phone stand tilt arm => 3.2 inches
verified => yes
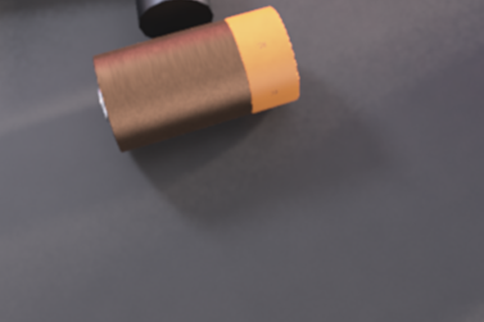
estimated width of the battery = 1.2 inches.
